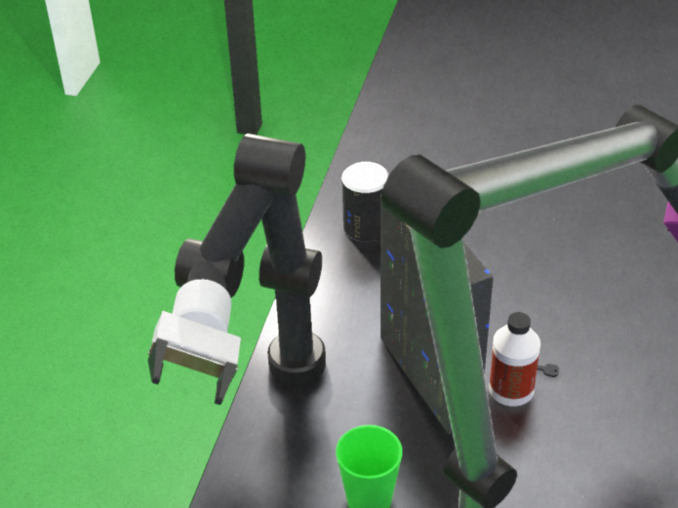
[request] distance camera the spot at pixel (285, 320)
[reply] I'd say 1.6 m.
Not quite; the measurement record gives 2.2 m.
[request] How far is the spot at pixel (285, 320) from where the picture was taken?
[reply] That's 2.2 m.
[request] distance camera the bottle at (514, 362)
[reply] The camera is 2.2 m from the bottle at (514, 362).
